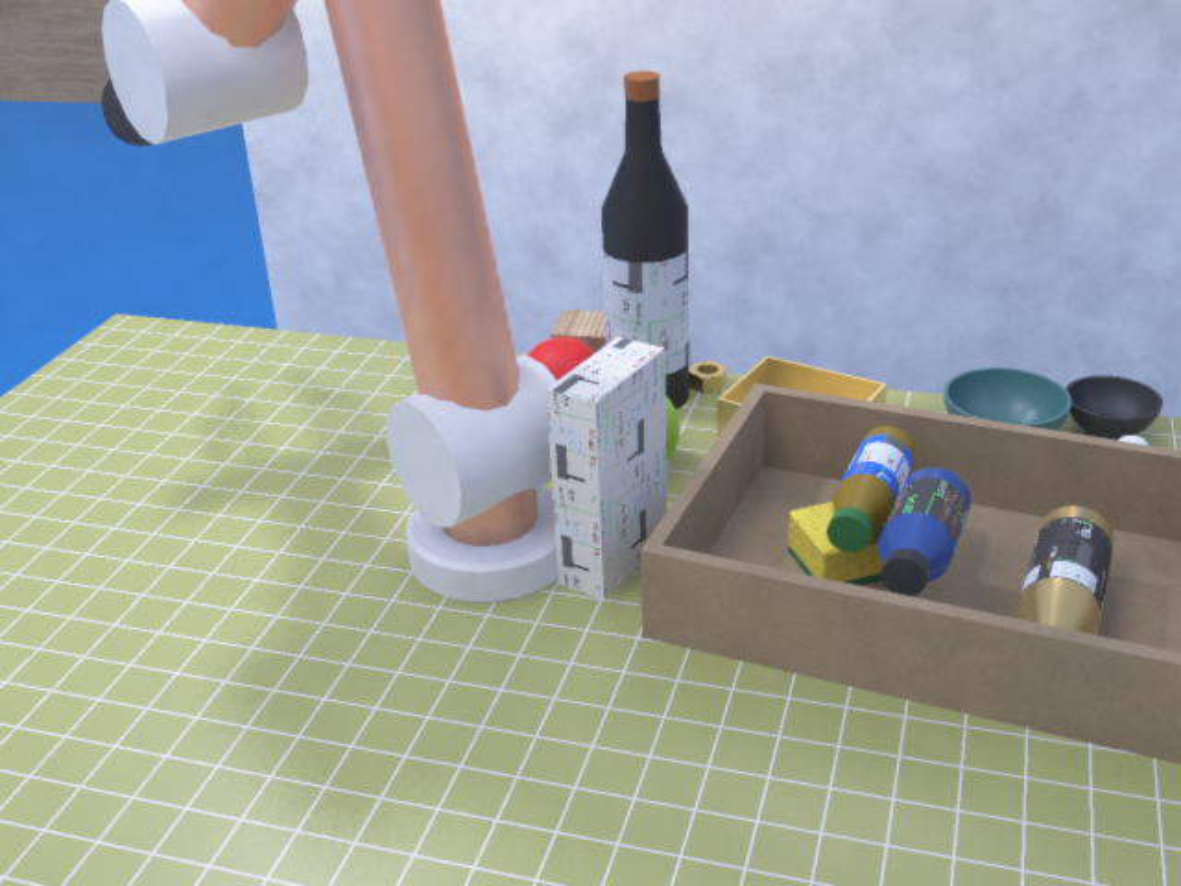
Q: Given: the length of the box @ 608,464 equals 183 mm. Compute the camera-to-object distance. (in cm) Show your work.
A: Physical size ≈ 18.3 cm (given)
Opposite edges: (605, 346), (609, 593)
Apparent size = √((609 - 605)² + (593 - 346)²) = 247 px
Focal length ≈ 1360 px
Depth = focal length · physical size / apparent size = 1360 · 18.3 / 247 = 100.8 cm
